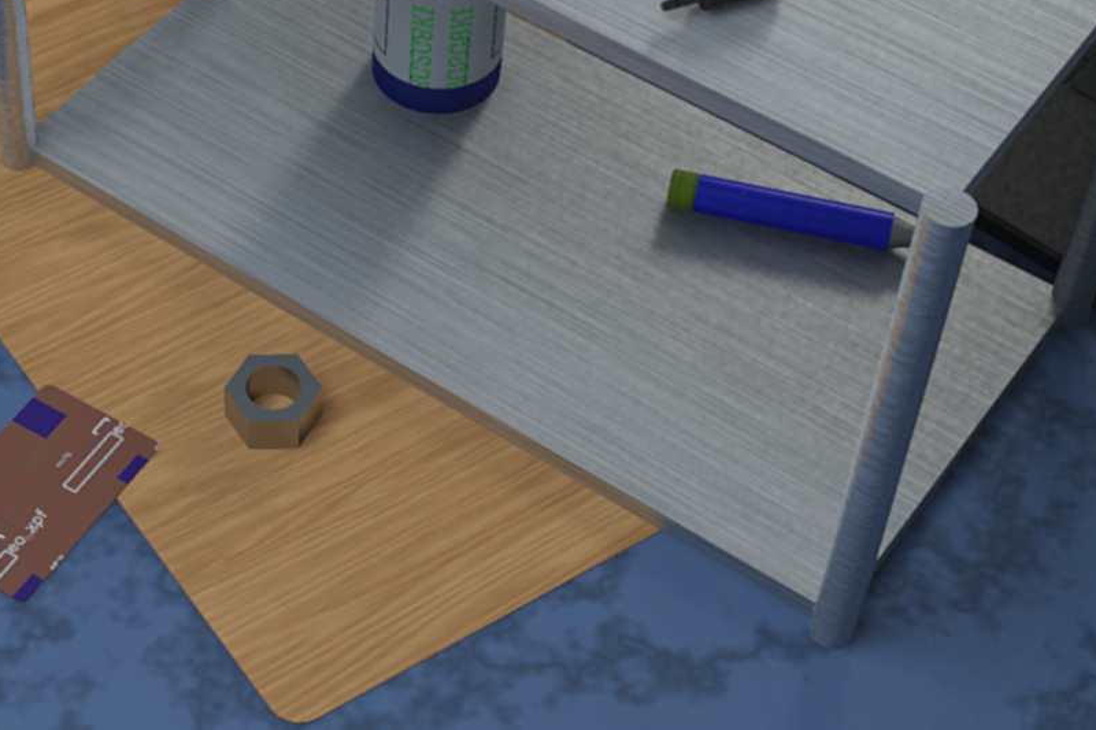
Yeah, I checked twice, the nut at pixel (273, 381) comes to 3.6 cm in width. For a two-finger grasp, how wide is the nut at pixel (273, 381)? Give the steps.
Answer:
True size ≈ 3.6 cm (as stated)
No estimate is needed, so the answer is 3.6 cm.
